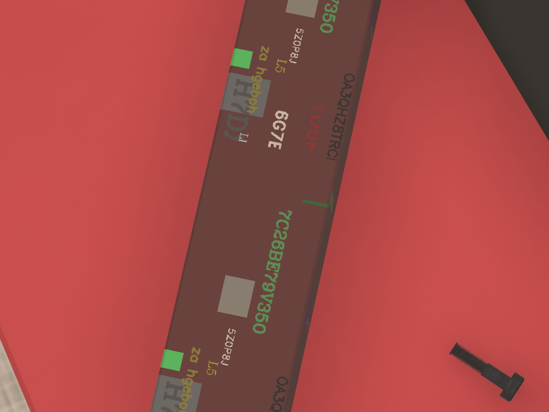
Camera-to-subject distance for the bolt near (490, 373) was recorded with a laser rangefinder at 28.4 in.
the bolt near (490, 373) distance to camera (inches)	28.4
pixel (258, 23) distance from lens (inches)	28.3
